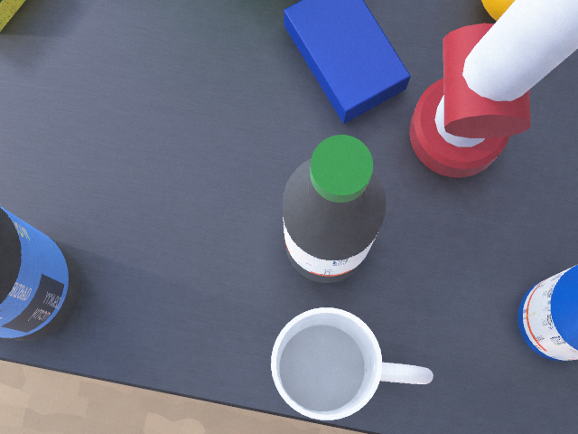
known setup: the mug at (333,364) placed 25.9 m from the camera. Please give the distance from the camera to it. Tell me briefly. 25.9 m can't be right. It looks like about 25.9 inches.
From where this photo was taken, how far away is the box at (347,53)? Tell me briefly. The camera is 26.4 inches from the box at (347,53).
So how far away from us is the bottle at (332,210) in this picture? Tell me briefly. Somewhere near 19.1 inches.
